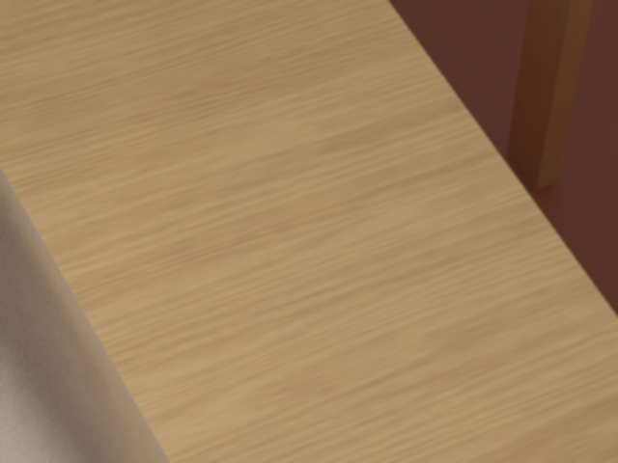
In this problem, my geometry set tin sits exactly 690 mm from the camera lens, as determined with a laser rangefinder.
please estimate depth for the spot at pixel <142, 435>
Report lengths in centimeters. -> ~42cm
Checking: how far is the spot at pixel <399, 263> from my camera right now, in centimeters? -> ~83.5cm
